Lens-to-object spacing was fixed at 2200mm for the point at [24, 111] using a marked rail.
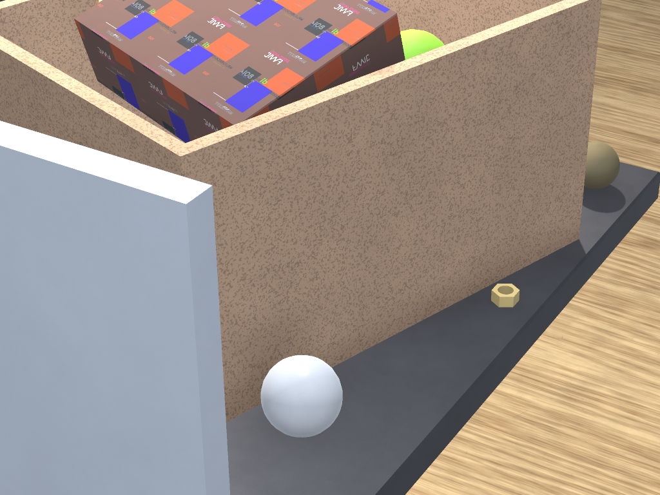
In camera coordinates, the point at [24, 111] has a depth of 2200mm.
